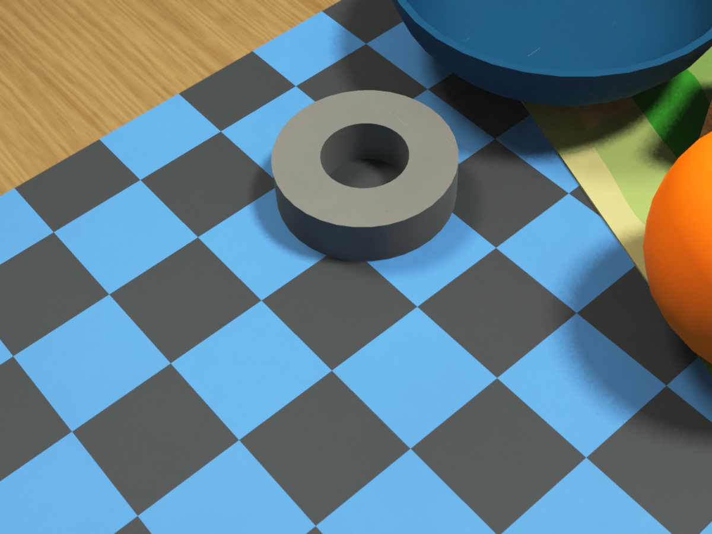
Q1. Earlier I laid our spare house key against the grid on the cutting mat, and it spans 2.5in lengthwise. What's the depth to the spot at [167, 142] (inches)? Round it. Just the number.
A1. 16

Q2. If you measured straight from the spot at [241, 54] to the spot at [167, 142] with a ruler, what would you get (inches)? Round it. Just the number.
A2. 57

